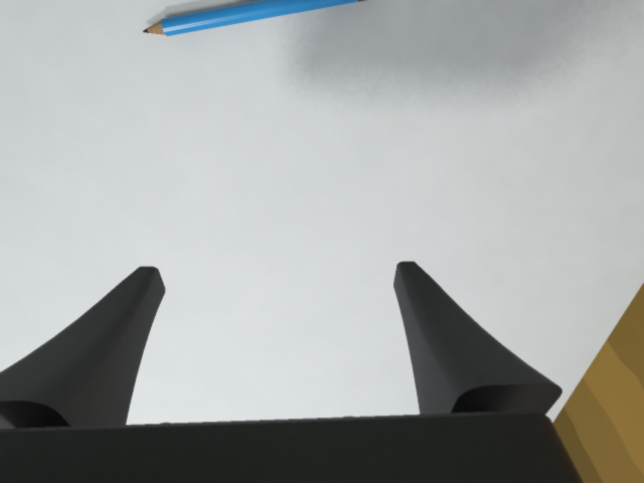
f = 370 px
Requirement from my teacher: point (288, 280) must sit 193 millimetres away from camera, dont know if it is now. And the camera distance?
The depth is 299 millimetres.
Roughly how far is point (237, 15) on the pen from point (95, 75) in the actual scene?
~88 millimetres
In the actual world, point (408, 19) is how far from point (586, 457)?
About 940 millimetres, straight-line.
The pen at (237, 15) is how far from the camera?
That's 177 millimetres.
